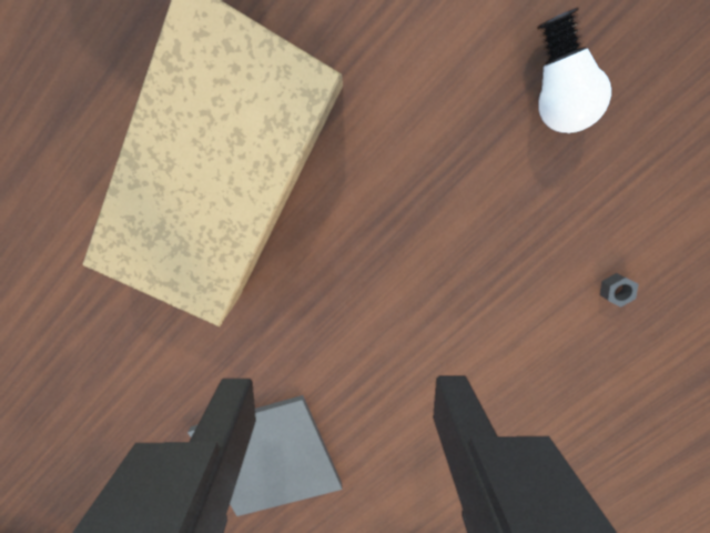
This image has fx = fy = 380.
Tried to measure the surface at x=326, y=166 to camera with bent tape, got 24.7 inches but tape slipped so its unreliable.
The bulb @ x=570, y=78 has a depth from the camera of 5.3 inches.
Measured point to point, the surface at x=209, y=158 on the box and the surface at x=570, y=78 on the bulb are 5.1 inches apart.
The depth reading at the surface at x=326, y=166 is 6.3 inches.
